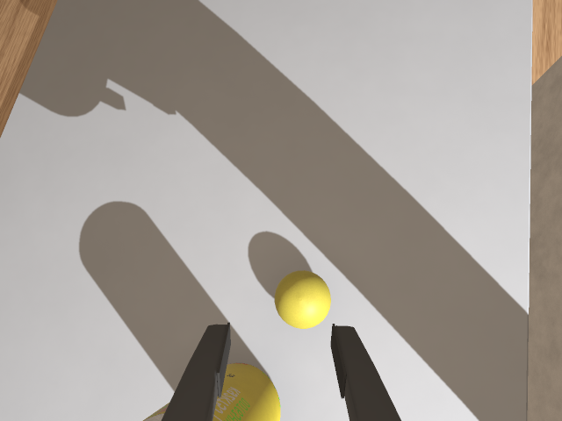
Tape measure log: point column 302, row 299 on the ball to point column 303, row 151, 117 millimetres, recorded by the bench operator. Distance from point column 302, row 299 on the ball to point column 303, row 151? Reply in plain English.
A string stretched from point column 302, row 299 on the ball to point column 303, row 151 would measure 117 millimetres.
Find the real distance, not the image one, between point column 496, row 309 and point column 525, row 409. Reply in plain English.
From point column 496, row 309 to point column 525, row 409 it is 57 millimetres.
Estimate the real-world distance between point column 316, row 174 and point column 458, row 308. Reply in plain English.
A straight line from point column 316, row 174 to point column 458, row 308 would be 132 millimetres long.
